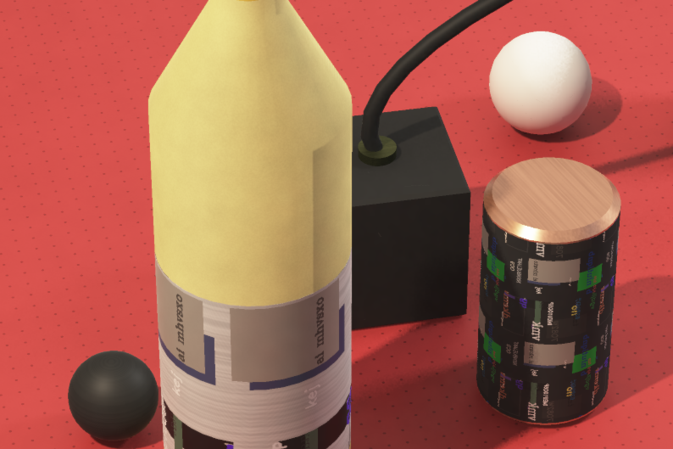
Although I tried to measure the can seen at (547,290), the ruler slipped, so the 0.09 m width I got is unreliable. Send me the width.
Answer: 0.06 m, roughly.
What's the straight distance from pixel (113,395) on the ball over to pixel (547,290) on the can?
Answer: I'd say 0.21 m.
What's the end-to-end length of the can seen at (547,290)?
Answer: I'd say 0.13 m.
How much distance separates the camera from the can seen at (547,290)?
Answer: 1.49 m.
